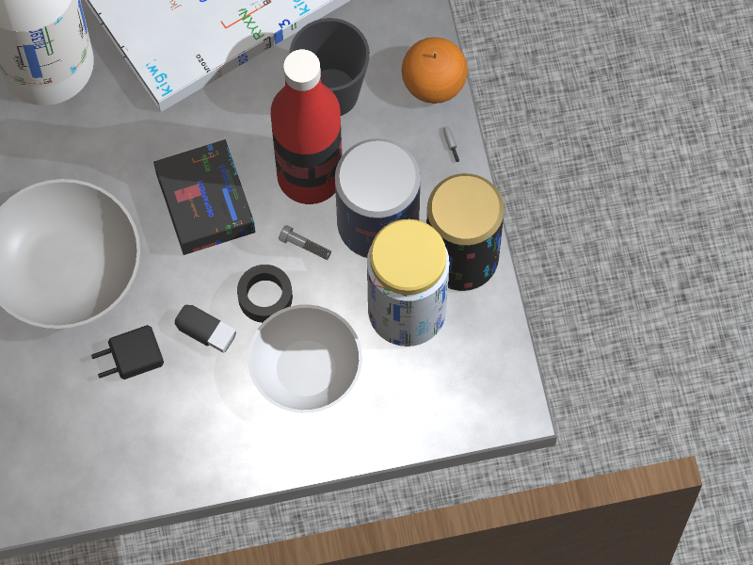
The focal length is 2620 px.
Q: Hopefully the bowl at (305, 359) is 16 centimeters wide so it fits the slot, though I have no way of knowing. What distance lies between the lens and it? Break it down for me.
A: Physical span: about 10.0 cm
Endpoints: (248, 358), (361, 358)
Span in the image = 361 - 248 = 113 px
Distance = focal length * physical span / span in the image = 2620 * 10.0 / 113 = 231.9 cm
